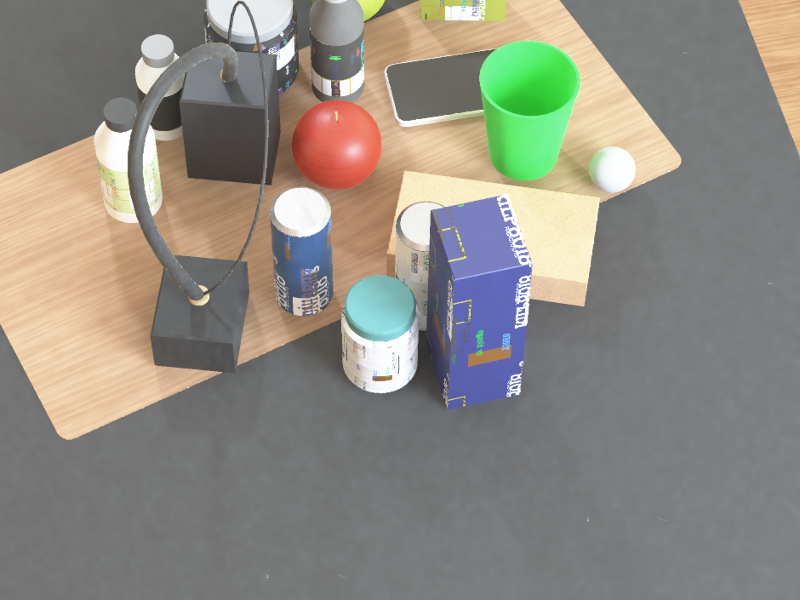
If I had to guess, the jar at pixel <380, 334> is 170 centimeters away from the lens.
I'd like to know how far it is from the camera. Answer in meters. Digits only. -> 1.94
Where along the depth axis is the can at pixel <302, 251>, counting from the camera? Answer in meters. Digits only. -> 1.98
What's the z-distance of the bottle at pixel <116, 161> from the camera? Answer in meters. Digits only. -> 2.06
